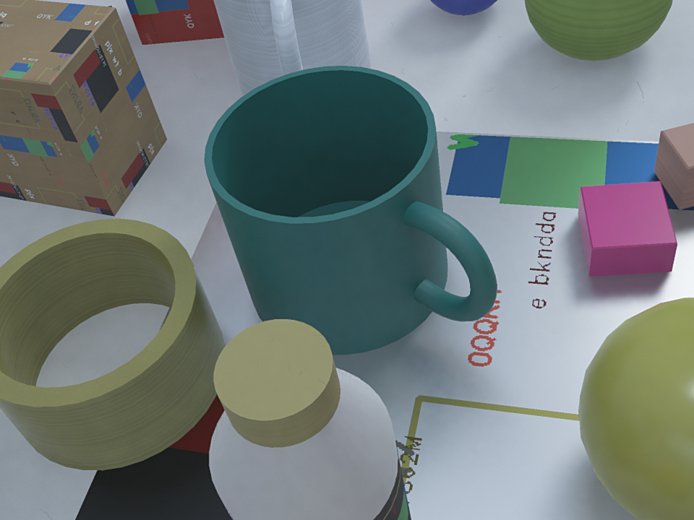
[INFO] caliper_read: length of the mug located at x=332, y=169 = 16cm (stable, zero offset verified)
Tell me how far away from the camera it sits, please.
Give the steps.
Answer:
Physical size = 16.0 cm (as stated)
Endpoints: (295, 71), (393, 342)
Size in the image = sqrt((393 - 295)^2 + (342 - 71)^2) = 288 px
Focal length ≈ 880 px
Depth = focal length * physical size / size in the image = 880 * 16.0 / 288 = 48.9 cm
